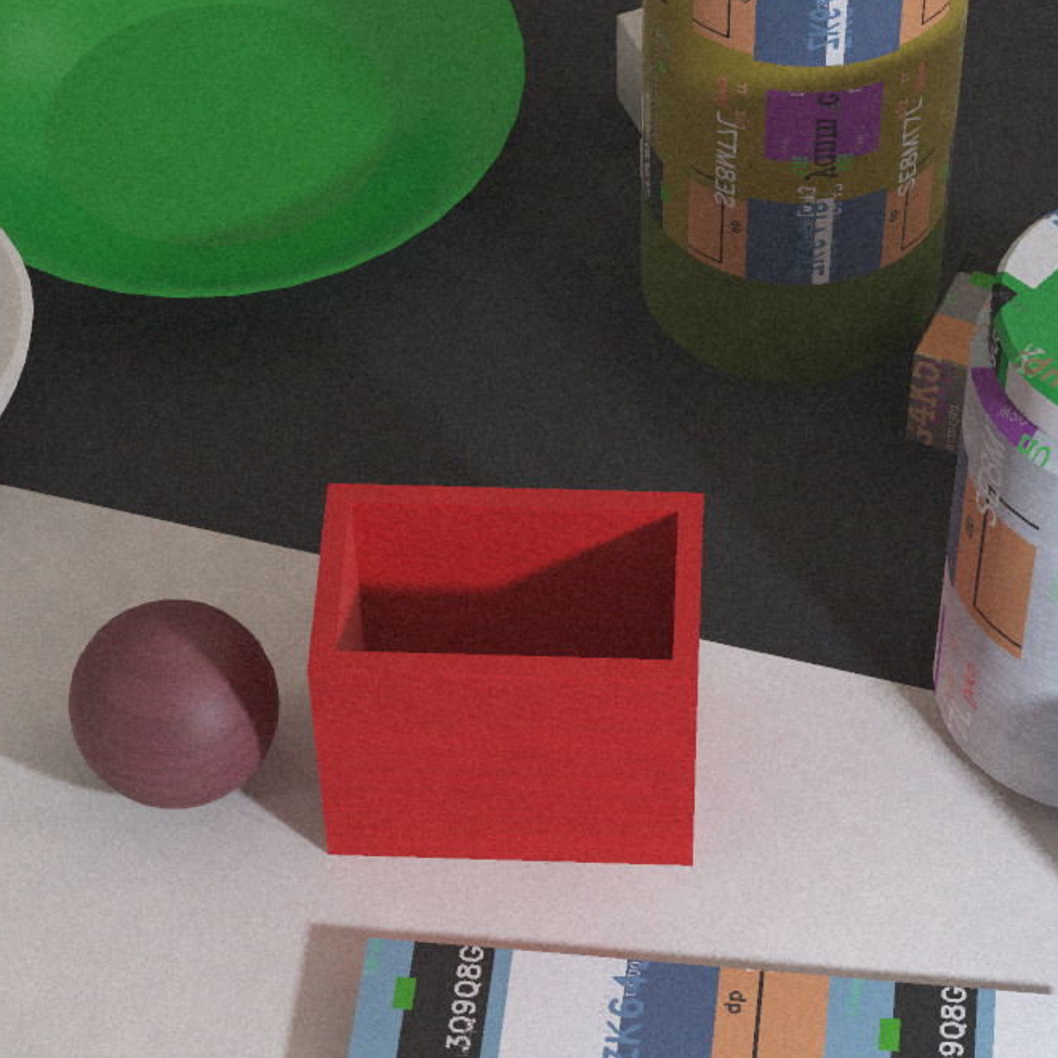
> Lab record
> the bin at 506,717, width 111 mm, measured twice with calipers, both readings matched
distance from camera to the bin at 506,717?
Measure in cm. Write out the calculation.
True size = 11.1 cm (as stated)
Endpoints: (307, 668), (696, 679)
Size in pixels = sqrt((696 - 307)^2 + (679 - 668)^2) = 389 px
Focal length ≈ 3540 px
Distance = focal length * true size / size in pixels = 3540 * 11.1 / 389 = 101.0 cm
